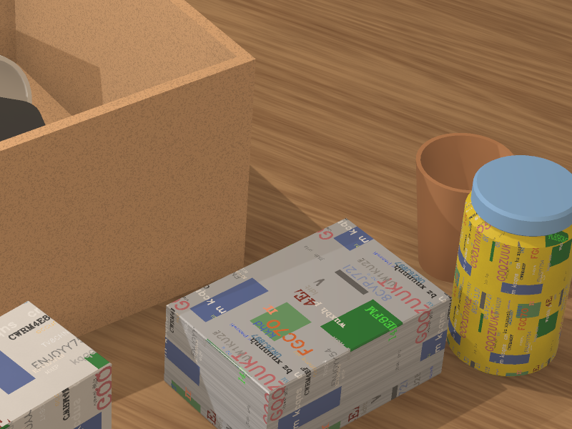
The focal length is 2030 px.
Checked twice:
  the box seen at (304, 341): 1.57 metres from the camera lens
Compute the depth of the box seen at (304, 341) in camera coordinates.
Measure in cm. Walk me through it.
Distance from the camera = 157.0 cm (as stated)
No estimate is needed, so the answer is 157.0 cm.
